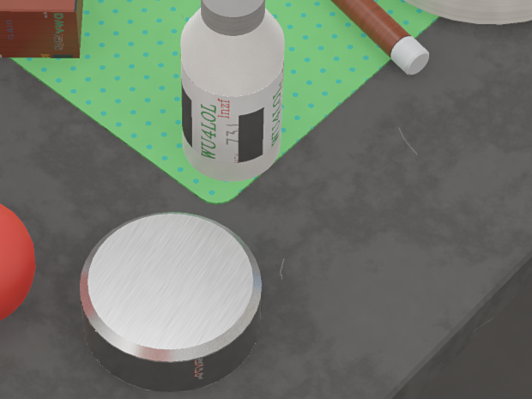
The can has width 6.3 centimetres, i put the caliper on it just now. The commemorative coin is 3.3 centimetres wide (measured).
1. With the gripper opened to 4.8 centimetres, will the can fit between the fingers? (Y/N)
N
